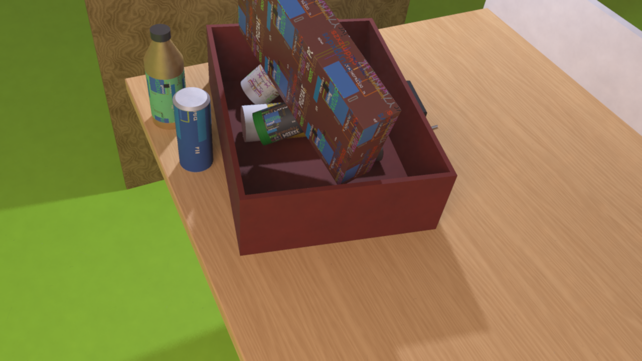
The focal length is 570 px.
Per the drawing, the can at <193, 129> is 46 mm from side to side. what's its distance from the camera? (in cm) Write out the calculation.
Real size = 4.6 cm (given)
Edge pixels: (176, 131), (211, 127)
Apparent size = sqrt((211 - 176)**2 + (131 - 127)**2) = 35 px
Depth = focal length * real size / apparent size = 570 * 4.6 / 35 = 74.9 cm
